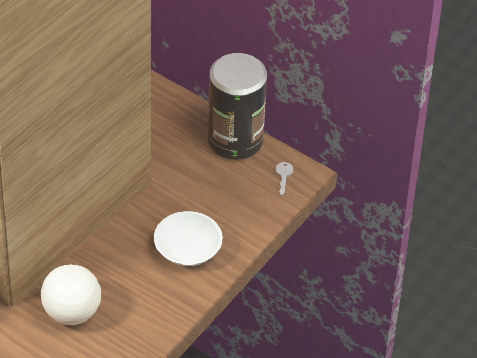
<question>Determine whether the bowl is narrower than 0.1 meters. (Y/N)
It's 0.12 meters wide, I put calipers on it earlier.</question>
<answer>N</answer>
